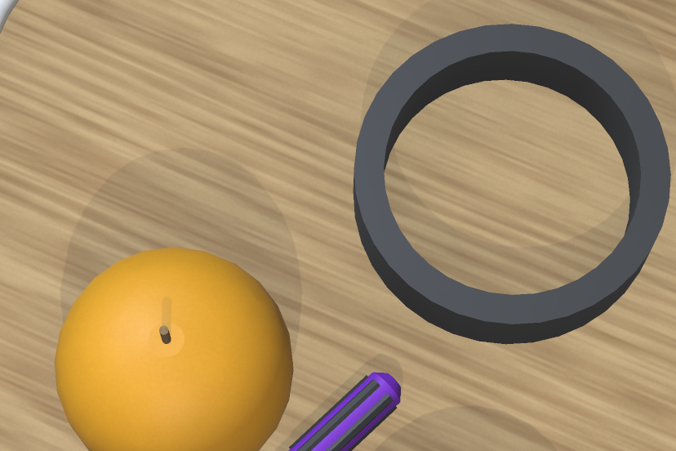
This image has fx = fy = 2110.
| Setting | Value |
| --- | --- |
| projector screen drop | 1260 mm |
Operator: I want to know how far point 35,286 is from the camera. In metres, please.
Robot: 0.64 metres
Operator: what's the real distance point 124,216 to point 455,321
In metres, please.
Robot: 0.108 metres
